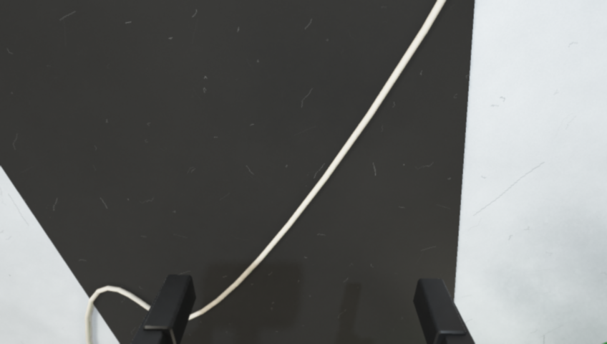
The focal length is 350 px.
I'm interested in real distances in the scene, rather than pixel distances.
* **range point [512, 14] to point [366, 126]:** 8 centimetres
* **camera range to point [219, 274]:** 23 centimetres
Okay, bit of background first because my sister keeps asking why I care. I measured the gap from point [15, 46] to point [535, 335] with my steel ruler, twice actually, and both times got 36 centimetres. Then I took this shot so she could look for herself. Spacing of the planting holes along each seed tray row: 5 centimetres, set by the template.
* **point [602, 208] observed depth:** 19 centimetres
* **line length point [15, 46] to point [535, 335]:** 36 centimetres
